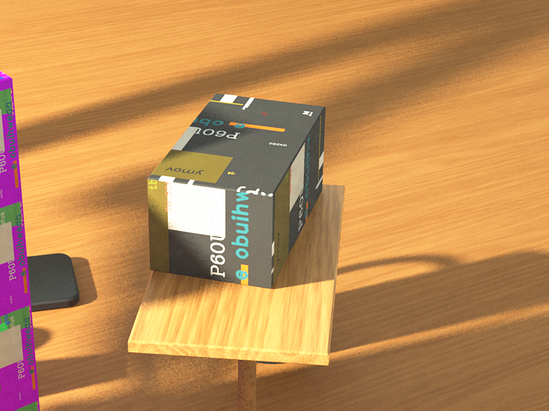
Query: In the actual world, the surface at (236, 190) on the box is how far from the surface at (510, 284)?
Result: 40.6 cm
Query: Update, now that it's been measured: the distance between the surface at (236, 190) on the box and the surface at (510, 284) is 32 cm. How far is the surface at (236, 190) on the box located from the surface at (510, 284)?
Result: 32 cm
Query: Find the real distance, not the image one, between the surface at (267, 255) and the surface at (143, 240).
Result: 31.1 cm
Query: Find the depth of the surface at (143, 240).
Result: 86.2 cm
